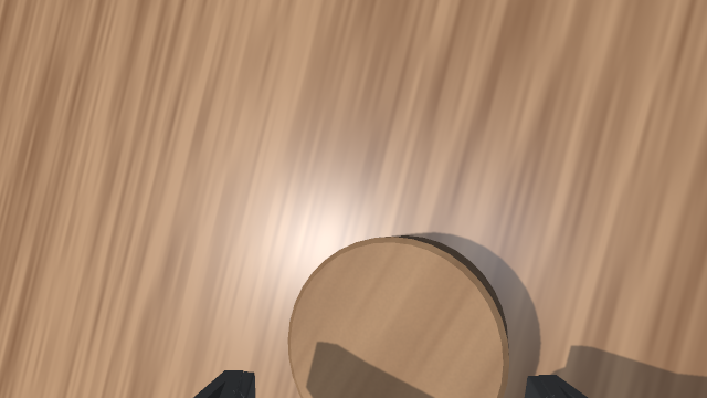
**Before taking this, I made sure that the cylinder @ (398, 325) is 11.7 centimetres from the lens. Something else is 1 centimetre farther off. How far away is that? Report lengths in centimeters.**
12.7 centimetres

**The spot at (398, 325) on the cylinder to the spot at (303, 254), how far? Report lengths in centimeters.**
4.3 centimetres

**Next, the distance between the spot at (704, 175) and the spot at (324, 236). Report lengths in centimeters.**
10.1 centimetres

